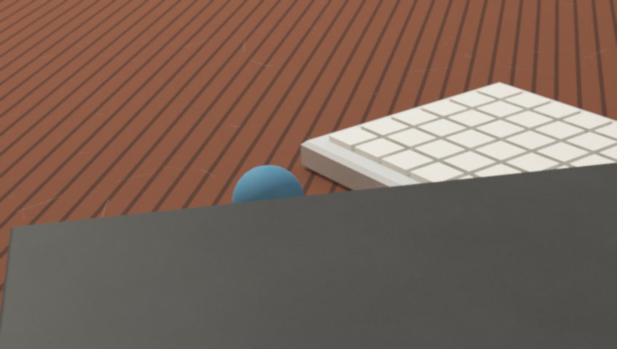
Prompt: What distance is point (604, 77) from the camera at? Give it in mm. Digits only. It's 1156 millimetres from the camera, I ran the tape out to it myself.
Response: 1156

